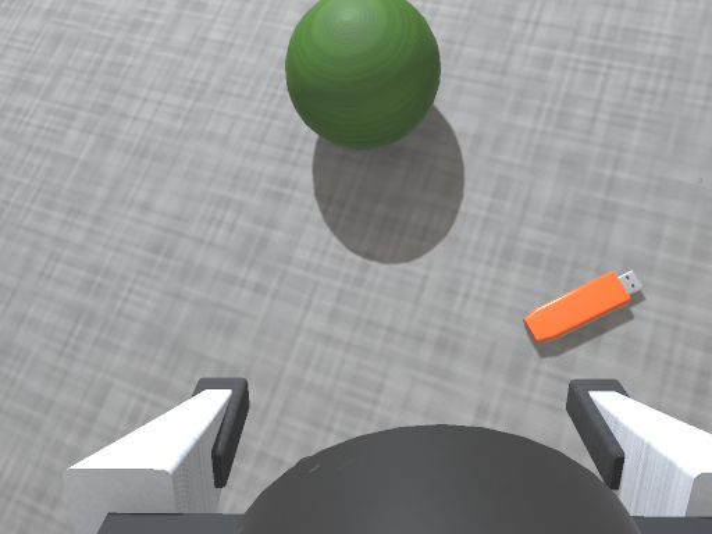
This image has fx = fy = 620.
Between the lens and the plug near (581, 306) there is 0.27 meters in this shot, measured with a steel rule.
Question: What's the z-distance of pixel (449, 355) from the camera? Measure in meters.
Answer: Depth: 0.282 meters.

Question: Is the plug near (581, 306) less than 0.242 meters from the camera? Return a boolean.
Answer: False

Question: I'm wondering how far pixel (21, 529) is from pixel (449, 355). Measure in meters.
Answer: Straight line: 0.218 meters.

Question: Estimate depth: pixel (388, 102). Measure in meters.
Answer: That's 0.269 meters.

